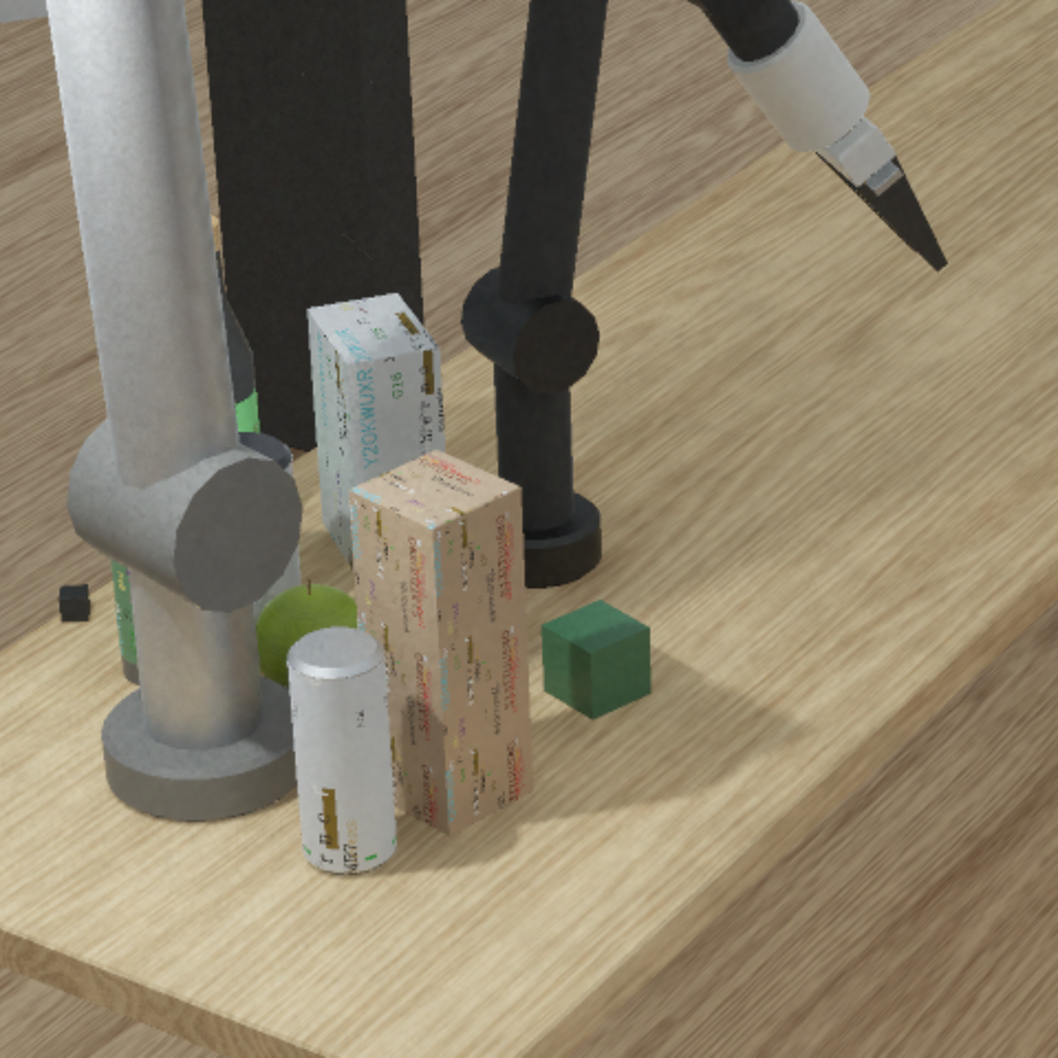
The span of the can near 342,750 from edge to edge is 5 centimeters.
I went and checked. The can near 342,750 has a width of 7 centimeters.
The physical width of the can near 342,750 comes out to 7 centimeters.
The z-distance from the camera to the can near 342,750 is 267 centimeters.
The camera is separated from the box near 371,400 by 306 centimeters.
